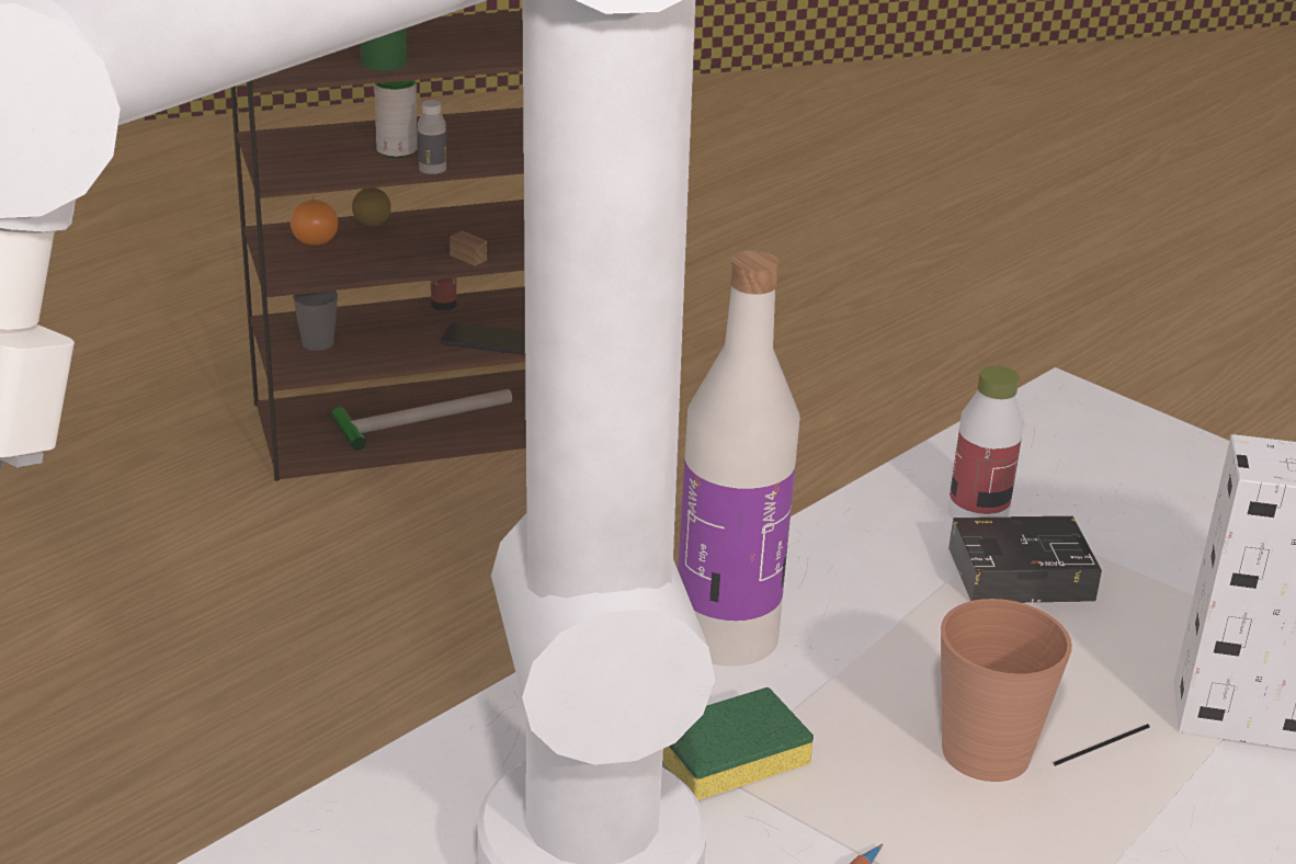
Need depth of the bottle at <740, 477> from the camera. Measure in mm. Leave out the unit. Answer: 1268
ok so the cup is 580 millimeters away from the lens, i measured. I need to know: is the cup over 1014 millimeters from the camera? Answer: nope
